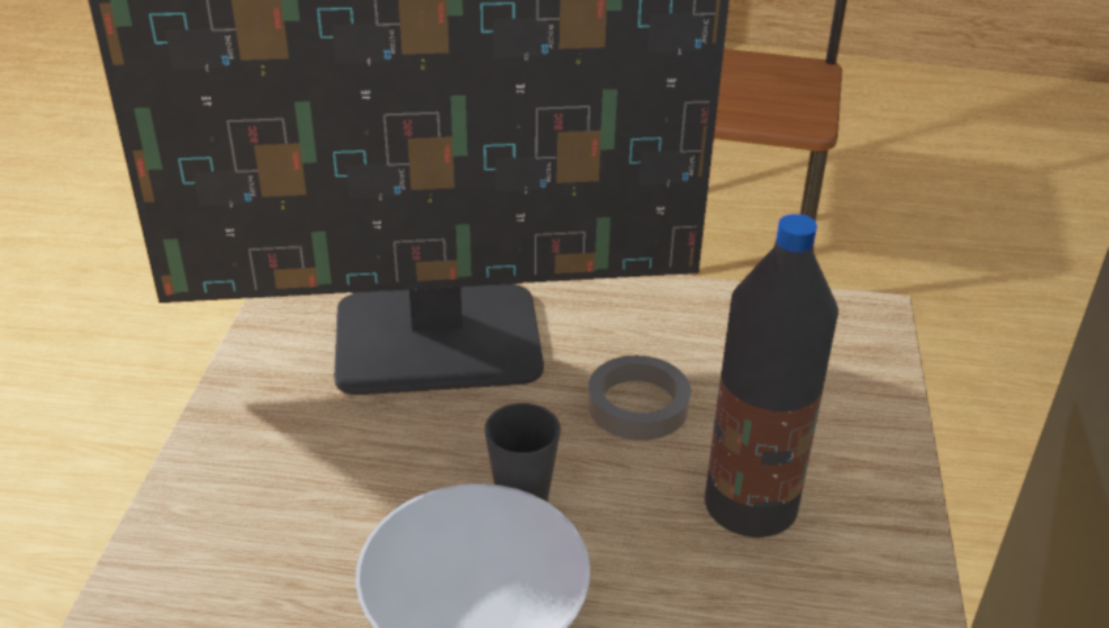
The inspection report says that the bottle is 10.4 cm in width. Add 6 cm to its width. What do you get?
16.4 cm.
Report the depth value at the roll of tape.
145.9 cm.
